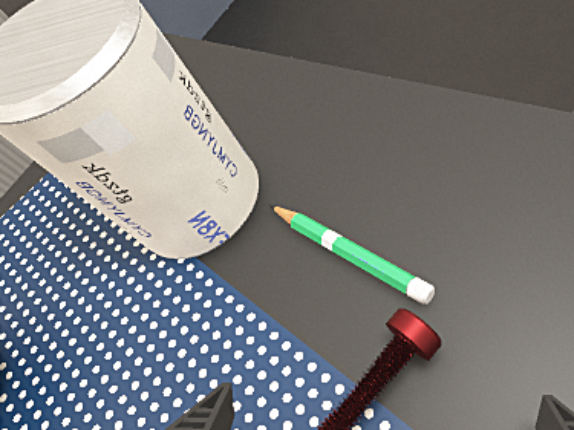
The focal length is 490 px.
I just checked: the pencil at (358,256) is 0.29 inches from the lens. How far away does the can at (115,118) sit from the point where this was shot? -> Approximately 7.8 inches.
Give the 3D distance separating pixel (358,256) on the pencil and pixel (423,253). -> The distance is about 1.2 inches.
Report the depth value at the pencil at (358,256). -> It looks closer to 8.8 inches, so I'd double-check that 0.29 inches.
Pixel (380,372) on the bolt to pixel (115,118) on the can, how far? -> roughly 5.4 inches
